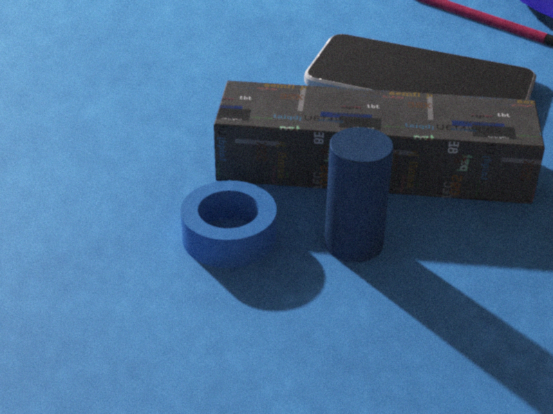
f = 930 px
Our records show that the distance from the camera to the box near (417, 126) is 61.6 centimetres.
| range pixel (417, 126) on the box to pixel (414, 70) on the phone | 14.6 centimetres |
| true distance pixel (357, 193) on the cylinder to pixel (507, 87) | 24.3 centimetres |
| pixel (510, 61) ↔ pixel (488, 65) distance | 3.7 centimetres |
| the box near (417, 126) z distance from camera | 61.6 centimetres |
